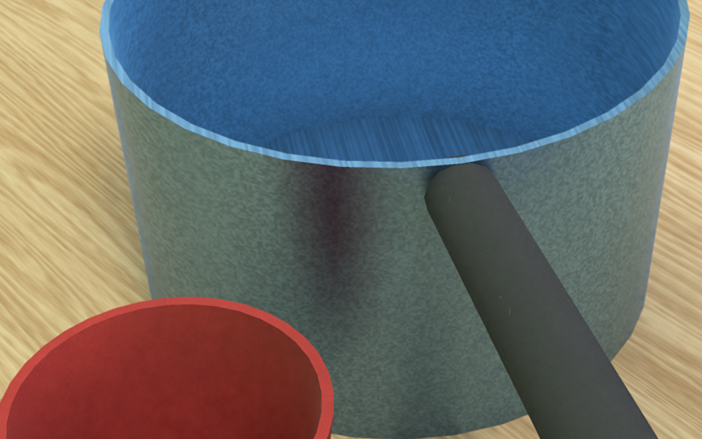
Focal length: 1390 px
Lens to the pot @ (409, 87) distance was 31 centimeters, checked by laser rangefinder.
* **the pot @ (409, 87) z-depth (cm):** 31
